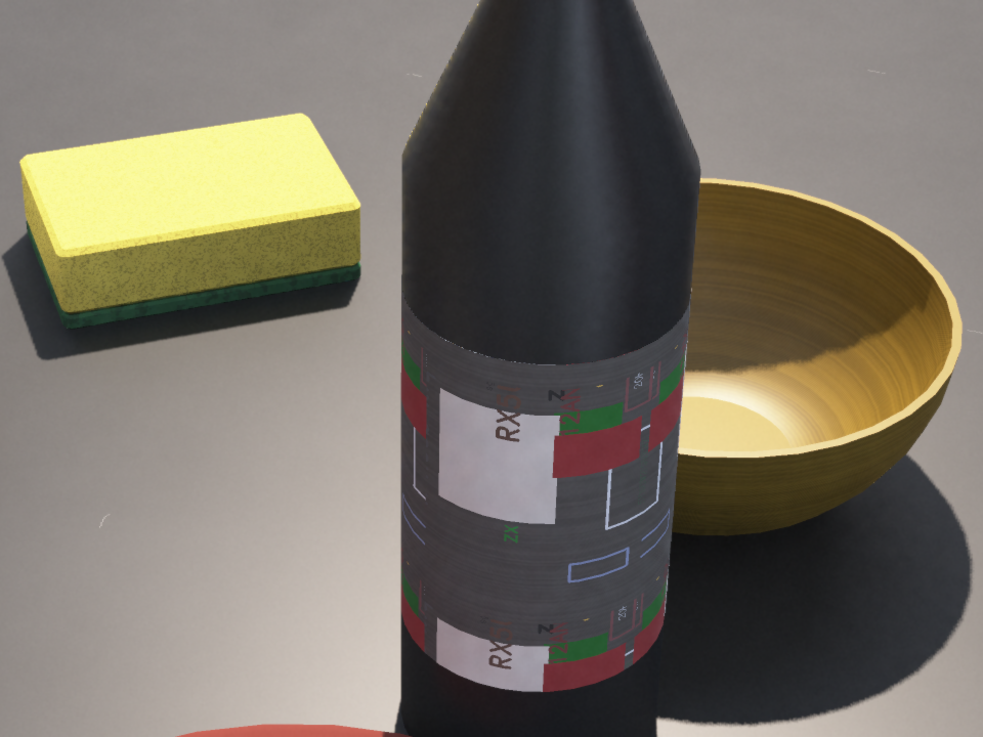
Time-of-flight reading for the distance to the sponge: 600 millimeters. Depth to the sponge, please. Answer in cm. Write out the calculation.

Depth ≈ 60.0 cm (given)
No estimate is needed, so the answer is 60.0 cm.
